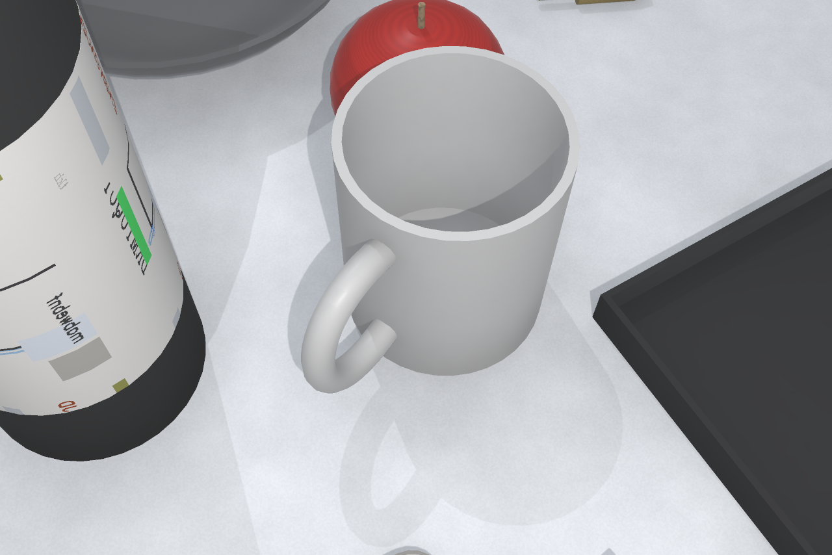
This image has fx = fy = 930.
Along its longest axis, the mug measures 111 millimeters.
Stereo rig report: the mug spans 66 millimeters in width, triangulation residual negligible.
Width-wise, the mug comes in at 66 millimeters.
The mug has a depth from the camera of 340 millimeters.
